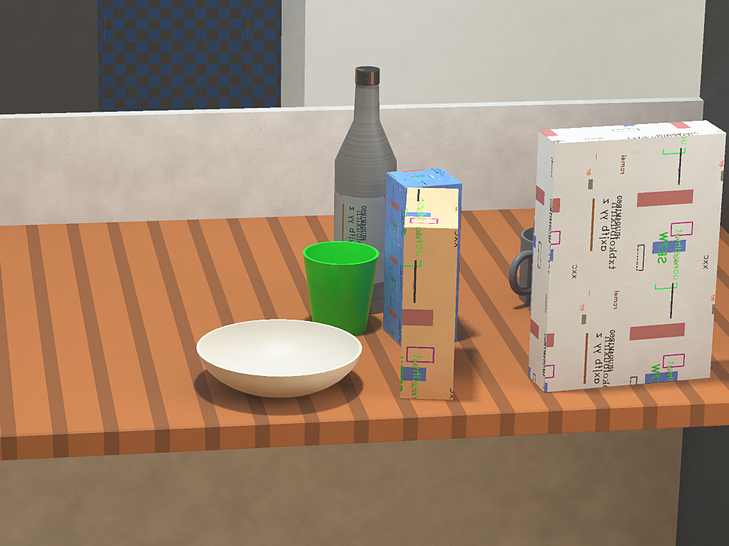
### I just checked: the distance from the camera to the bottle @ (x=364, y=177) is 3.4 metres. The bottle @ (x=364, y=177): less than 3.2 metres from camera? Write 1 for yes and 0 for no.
0

